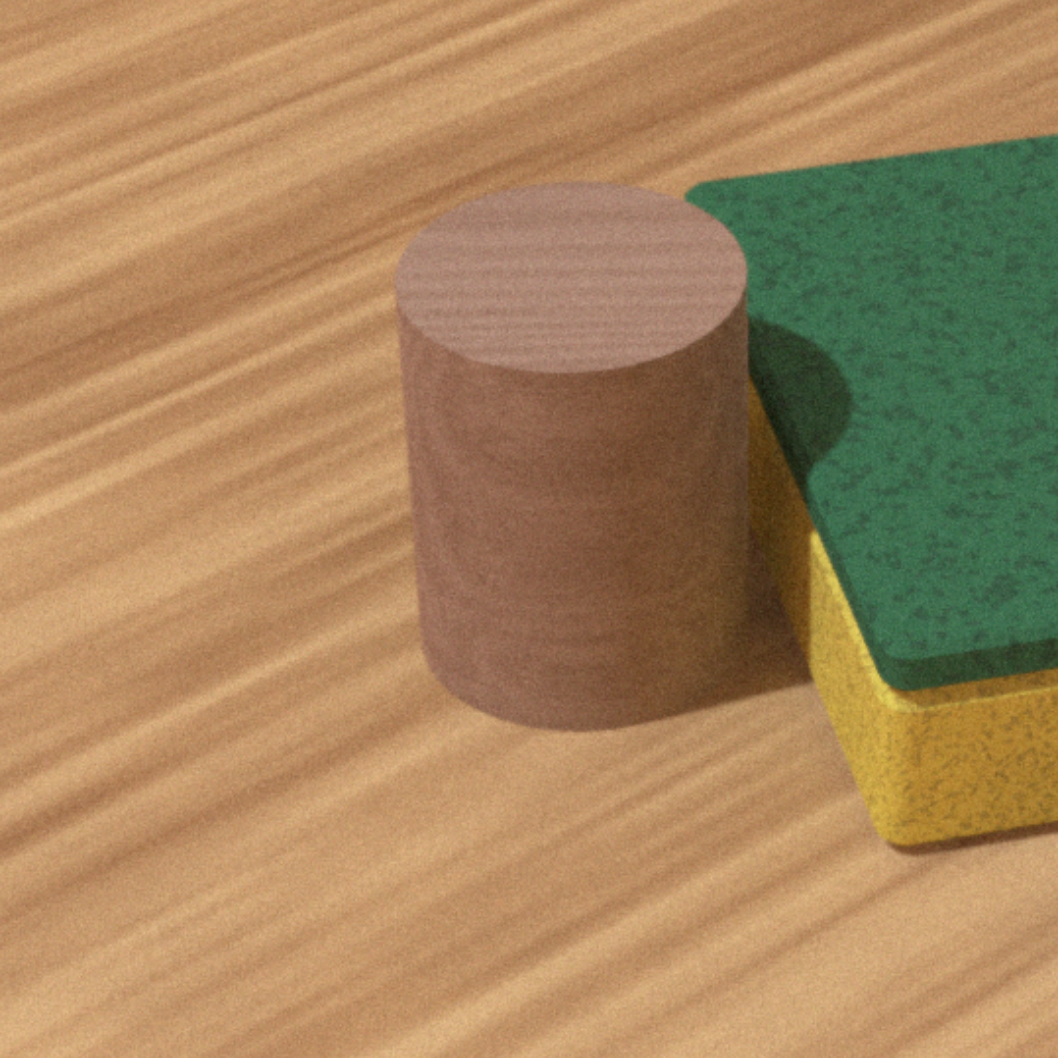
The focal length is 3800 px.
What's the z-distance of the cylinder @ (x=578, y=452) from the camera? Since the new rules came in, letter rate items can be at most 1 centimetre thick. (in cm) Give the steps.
True size ≈ 6.2 cm
Edges: (570, 181), (574, 731)
Size in the image = √((574 − 570)² + (731 − 181)²) = 550 px
Depth = focal length × true size ÷ size in the image = 3800 × 6.2 ÷ 550 = 42.8 cm
